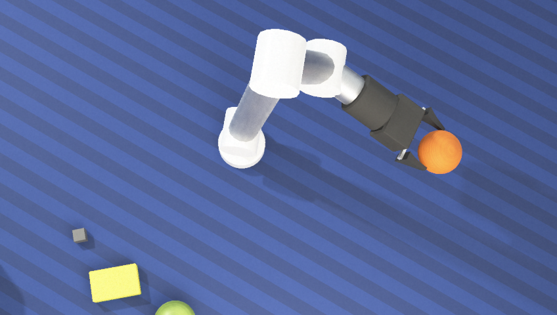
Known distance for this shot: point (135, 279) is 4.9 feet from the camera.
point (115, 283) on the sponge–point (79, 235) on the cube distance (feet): 0.4
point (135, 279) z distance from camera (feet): 4.9
